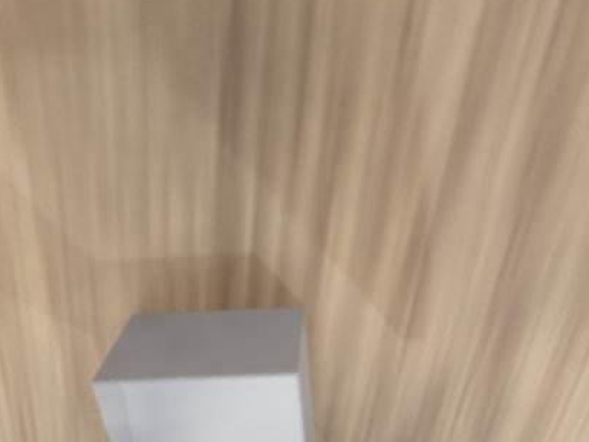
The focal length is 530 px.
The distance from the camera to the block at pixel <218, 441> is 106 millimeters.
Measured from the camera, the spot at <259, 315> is 117 millimeters away.
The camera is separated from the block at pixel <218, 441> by 106 millimeters.
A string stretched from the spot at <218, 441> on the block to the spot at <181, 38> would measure 78 millimeters.
